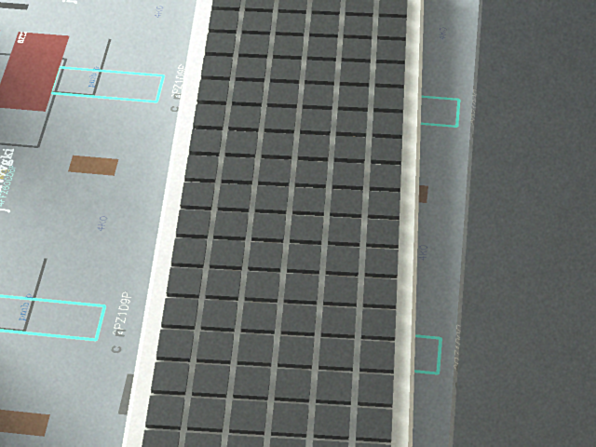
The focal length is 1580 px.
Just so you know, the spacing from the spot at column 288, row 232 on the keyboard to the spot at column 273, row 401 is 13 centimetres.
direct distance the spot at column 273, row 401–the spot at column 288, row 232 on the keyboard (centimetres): 13
